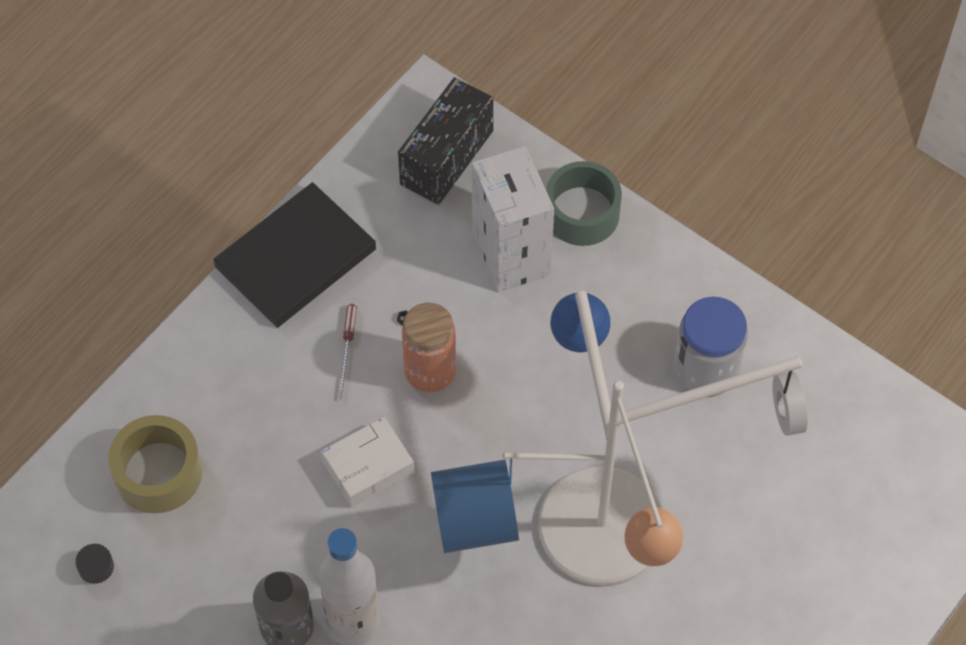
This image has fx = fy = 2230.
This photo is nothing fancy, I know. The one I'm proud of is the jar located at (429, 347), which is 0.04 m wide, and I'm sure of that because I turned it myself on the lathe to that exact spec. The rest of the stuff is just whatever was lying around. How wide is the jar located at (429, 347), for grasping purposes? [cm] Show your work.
Physical size = 4.0 cm (given)
There's nothing to calculate: the width is 4.0 cm.
